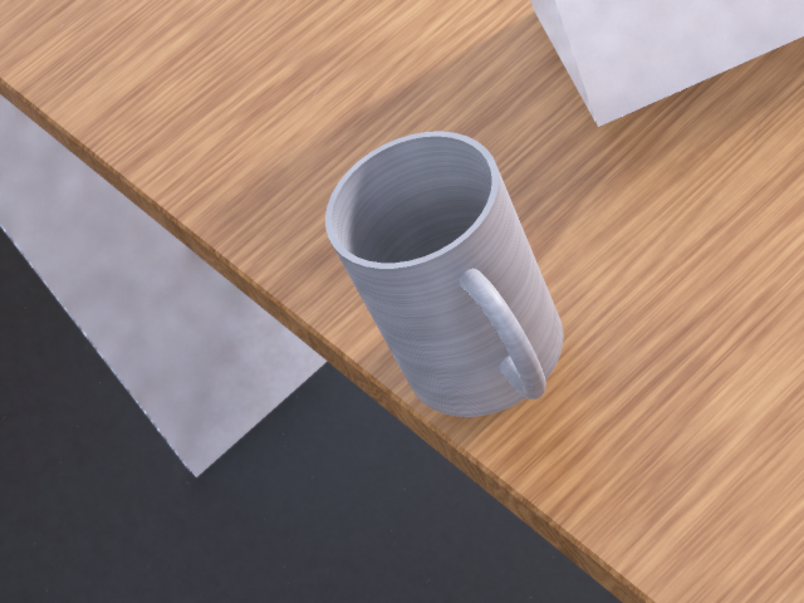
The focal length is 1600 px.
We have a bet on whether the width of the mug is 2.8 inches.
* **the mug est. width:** 3 inches
